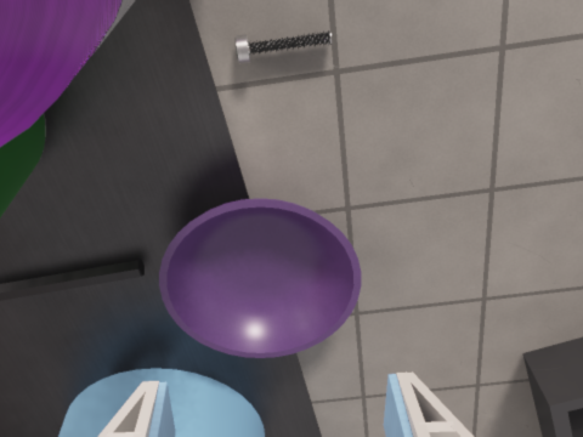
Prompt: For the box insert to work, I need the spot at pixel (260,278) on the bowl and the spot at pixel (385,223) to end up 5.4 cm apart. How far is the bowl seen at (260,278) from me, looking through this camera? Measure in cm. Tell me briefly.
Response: Maybe 25.4 cm.

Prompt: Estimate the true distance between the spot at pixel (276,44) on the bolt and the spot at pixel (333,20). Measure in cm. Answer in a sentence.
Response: The distance is about 2.2 cm.

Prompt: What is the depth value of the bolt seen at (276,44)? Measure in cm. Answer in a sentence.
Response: The depth is 19.8 cm.

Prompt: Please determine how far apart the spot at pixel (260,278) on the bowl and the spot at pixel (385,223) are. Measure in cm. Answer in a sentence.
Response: They're about 5.8 cm apart.

